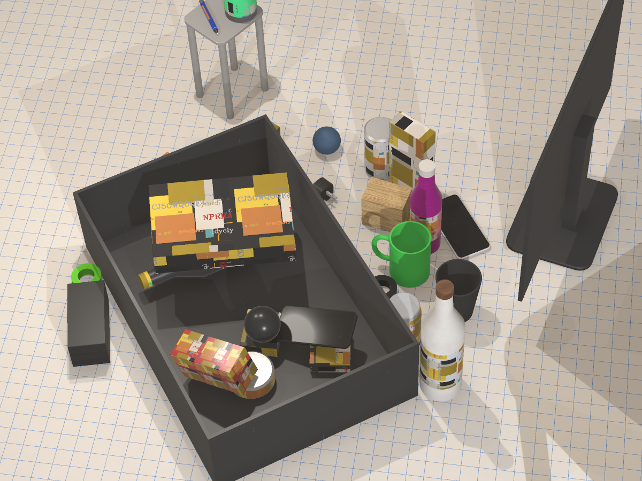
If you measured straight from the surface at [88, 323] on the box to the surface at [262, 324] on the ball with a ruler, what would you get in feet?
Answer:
Around 1.1 feet.
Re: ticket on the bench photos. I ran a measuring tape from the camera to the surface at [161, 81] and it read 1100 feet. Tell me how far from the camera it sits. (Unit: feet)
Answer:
That 1100 feet doesn't fit this picture. I'd estimate 11.3 feet.
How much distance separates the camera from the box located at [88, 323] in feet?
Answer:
Around 9.8 feet.
